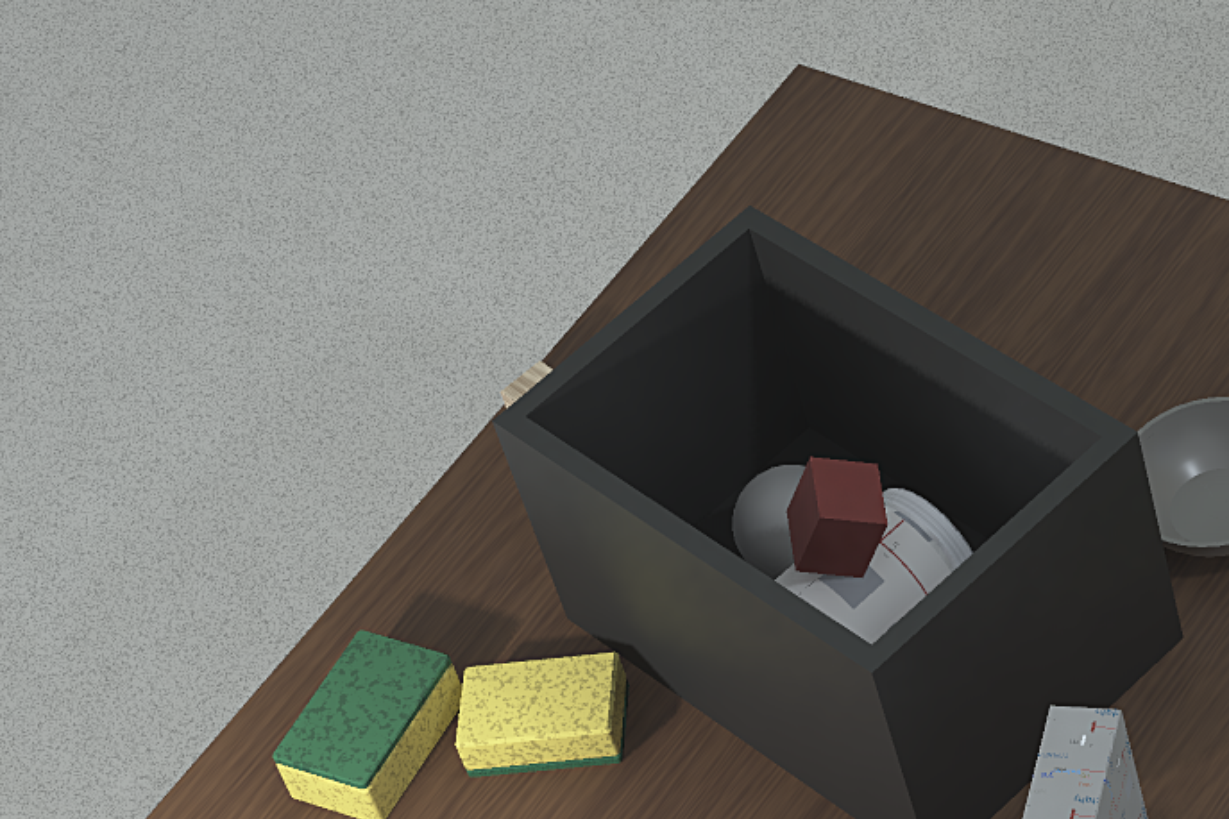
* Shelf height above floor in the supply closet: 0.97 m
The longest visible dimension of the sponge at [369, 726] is 0.11 m.
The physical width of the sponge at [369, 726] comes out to 0.07 m.
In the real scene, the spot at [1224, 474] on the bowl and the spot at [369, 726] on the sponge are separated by 0.5 m, point to point.
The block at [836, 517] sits 2.3 m from the camera.
